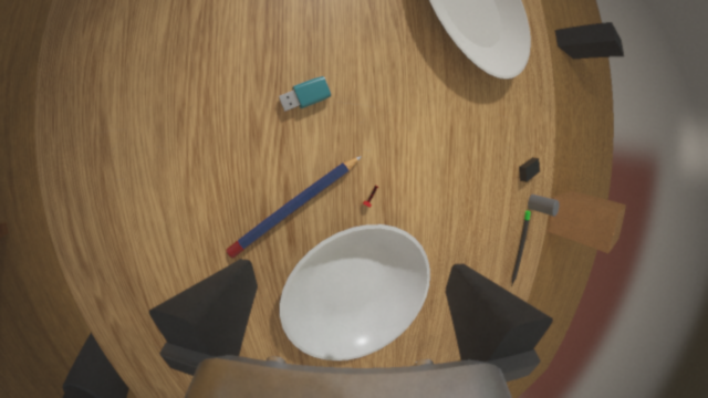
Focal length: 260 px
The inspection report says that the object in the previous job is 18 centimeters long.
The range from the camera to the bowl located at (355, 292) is 22.9 centimeters.
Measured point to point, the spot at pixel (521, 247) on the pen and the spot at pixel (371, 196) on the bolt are 27.8 centimeters apart.
